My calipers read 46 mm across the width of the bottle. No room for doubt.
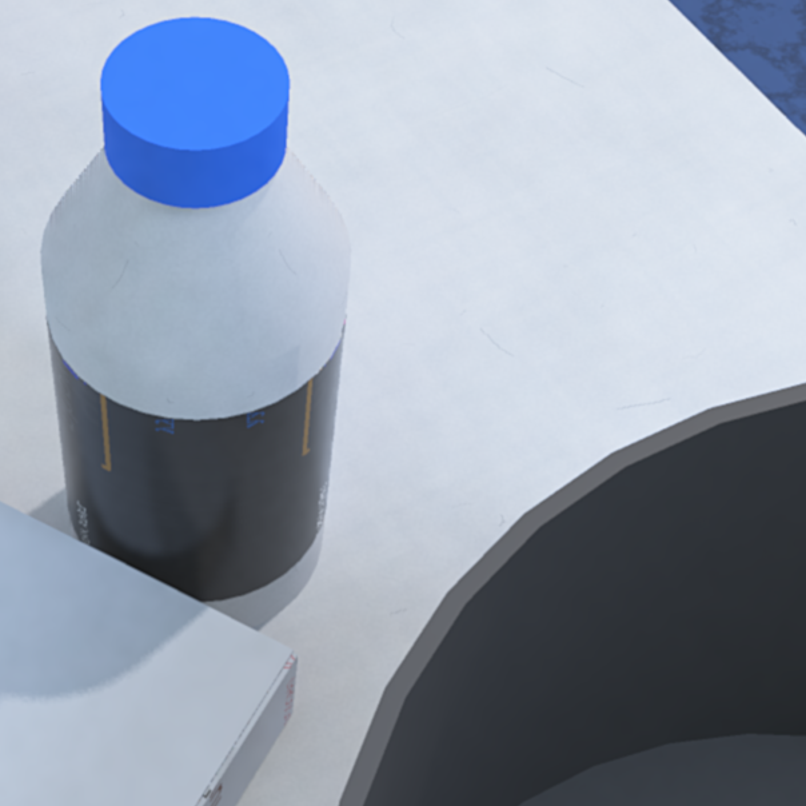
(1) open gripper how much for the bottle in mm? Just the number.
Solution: 46
